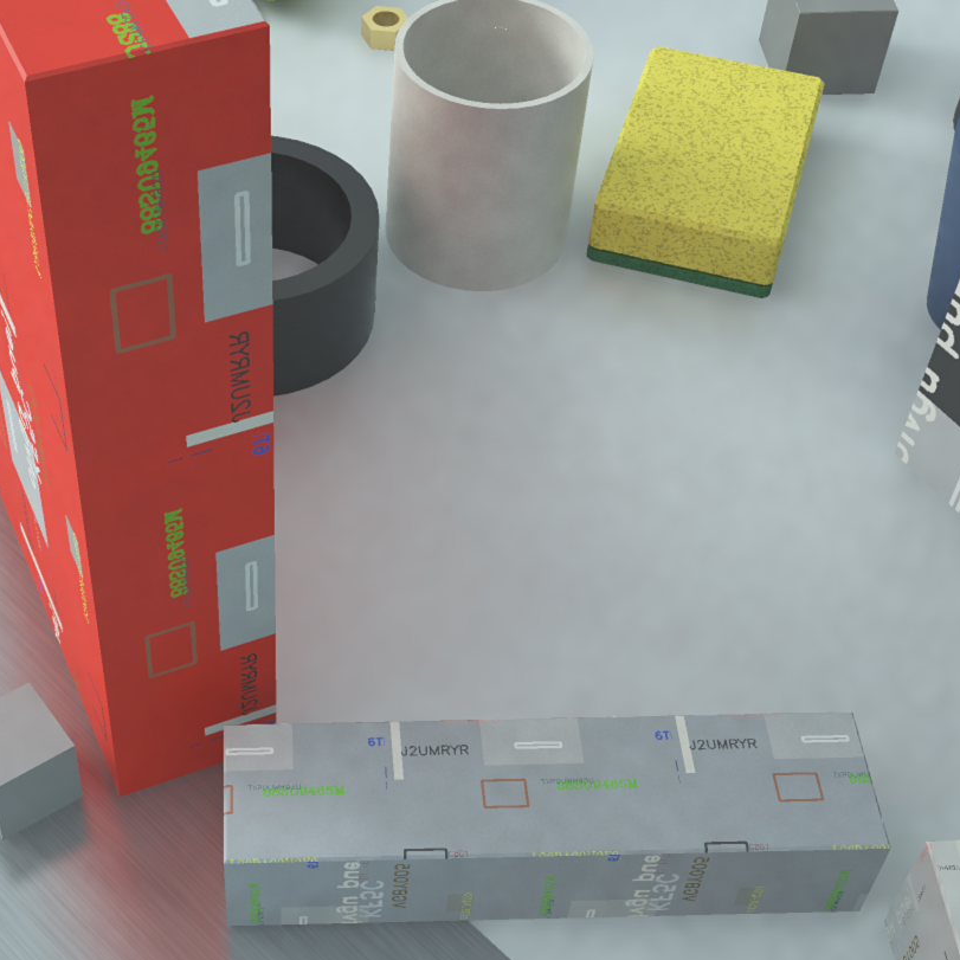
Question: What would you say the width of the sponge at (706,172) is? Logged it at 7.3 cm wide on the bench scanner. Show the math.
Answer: Physical span: about 7.3 cm (your figure)
Answer: 7.3 cm
